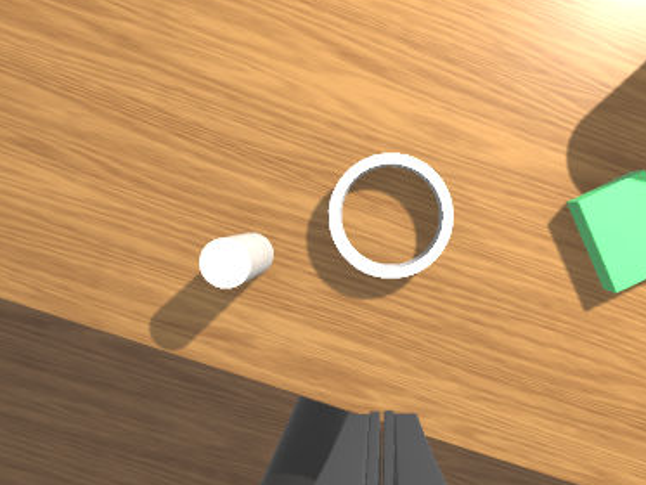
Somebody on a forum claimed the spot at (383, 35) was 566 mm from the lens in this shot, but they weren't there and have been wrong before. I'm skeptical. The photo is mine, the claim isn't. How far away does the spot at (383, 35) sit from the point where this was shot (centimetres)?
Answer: Approx. 37.7 cm.
